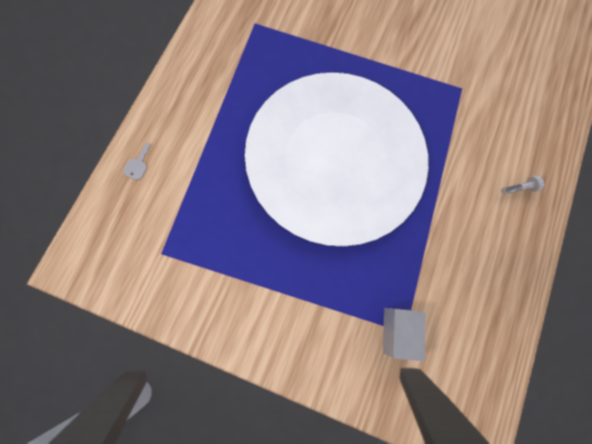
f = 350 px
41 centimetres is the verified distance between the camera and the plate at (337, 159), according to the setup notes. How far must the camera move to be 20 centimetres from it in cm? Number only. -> 21
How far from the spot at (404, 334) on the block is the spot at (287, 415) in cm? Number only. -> 100.6
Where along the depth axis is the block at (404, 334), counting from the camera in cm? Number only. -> 34.2
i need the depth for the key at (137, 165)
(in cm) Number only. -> 39.6
